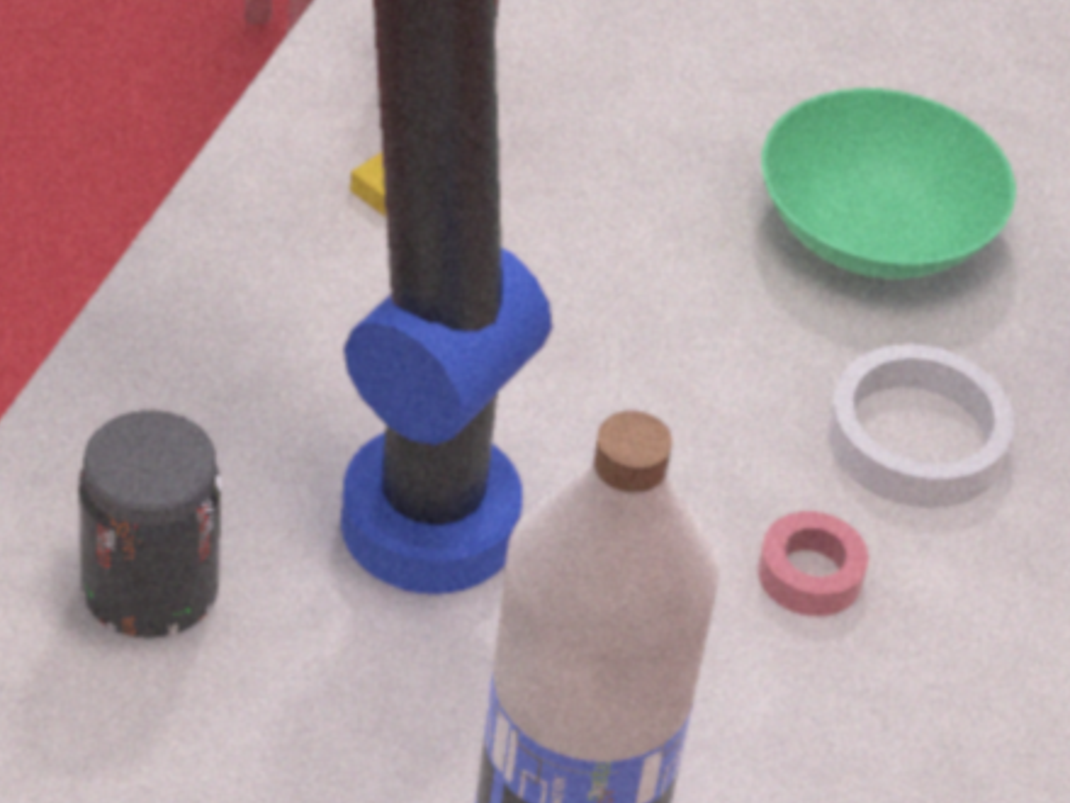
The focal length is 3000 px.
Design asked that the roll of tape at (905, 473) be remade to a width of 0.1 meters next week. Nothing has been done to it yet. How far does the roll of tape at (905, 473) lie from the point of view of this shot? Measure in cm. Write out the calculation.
Physical span ≈ 9.4 cm
Edges: (831, 406), (1007, 446)
Span in the image = √((1007 − 831)² + (446 − 406)²) = 180 px
Distance from the camera = focal length × physical span / span in the image = 3000 × 9.4 / 180 = 156.7 cm
